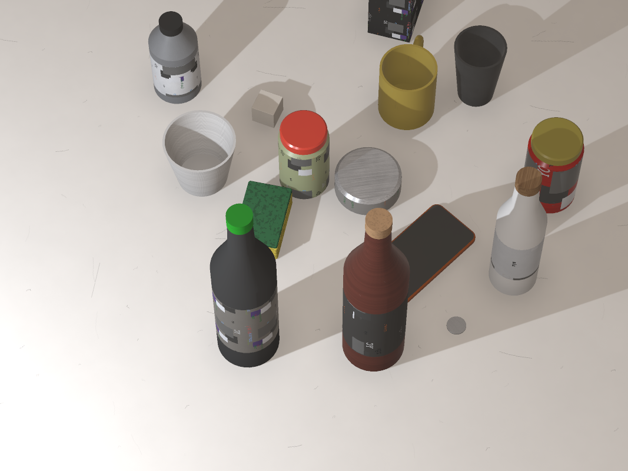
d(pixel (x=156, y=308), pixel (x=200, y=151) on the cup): 0.23 m.
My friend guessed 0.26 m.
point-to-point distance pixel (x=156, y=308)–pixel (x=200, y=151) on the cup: 0.23 m.
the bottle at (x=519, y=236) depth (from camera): 2.35 m.
